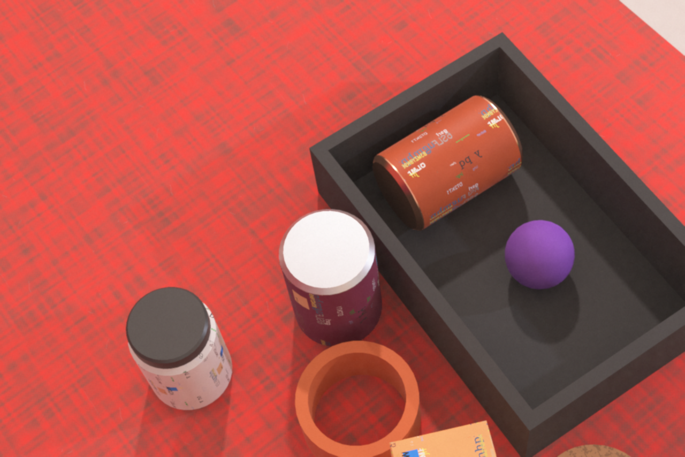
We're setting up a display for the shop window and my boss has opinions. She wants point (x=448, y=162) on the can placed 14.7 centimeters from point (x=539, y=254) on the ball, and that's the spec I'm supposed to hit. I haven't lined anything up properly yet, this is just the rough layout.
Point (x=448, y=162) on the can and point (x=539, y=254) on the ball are 10.7 centimeters apart.
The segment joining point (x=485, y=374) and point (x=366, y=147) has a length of 24.2 centimeters.
